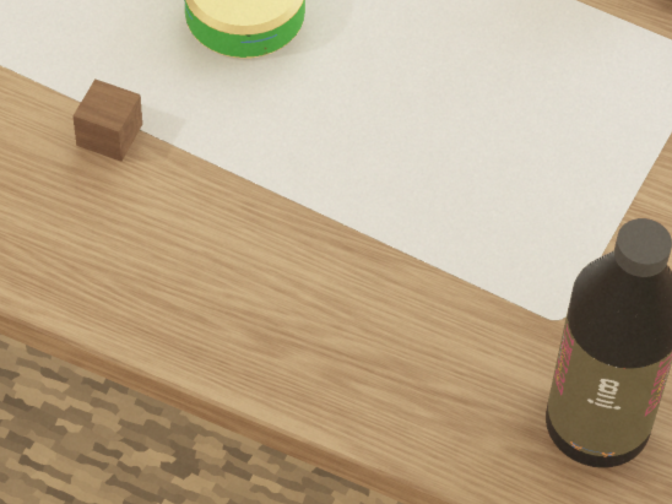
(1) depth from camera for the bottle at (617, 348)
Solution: 1.23m.
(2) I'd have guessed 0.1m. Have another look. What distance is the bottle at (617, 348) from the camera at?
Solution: 1.23m.
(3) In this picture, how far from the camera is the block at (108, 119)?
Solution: 1.44m.
